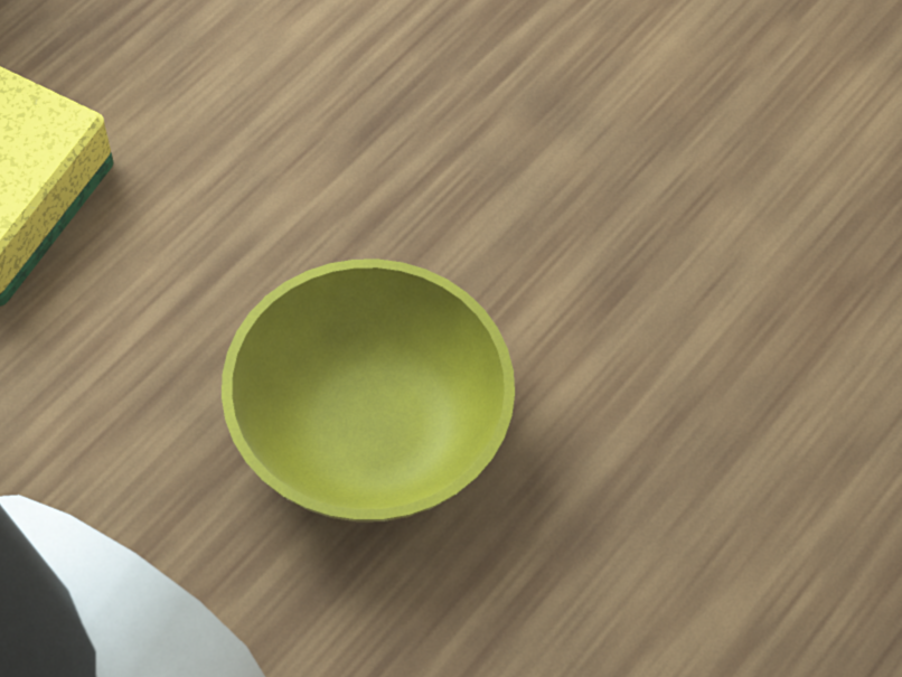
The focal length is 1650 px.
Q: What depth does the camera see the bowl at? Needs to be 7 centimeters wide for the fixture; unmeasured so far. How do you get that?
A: Physical size ≈ 8.4 cm
Endpoints: (222, 390), (514, 390)
Size in pixels = 514 - 222 = 292 px
Depth = focal length · physical size / size in pixels = 1650 · 8.4 / 292 = 47.5 cm
